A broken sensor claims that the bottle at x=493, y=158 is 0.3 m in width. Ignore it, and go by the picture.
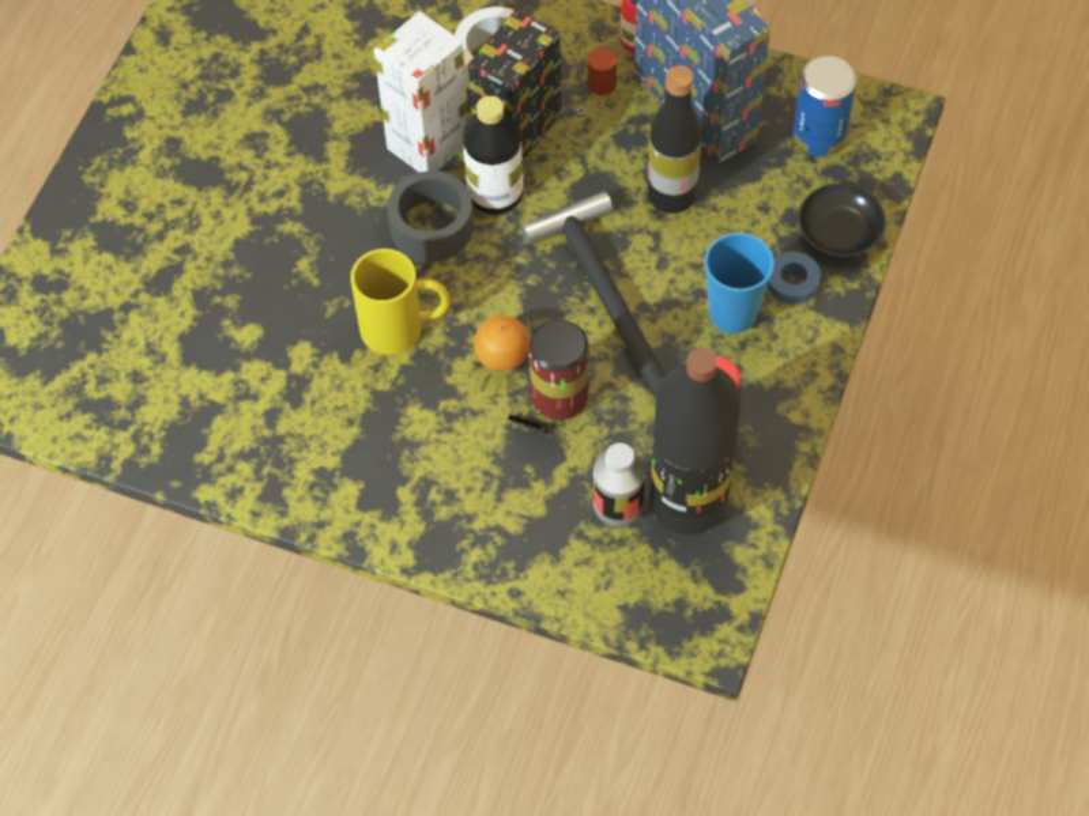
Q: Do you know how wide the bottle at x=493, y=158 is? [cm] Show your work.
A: Depth ~ 252.2 cm
Endpoints: (464, 157), (520, 154)
Size in pixels = sqrt((520 - 464)**2 + (157 - 154)**2) = 56 px
Focal length ~ 2140 px
Real size = depth * size in pixels / focal length = 252.2 * 56 / 2140 = 6.6 cm
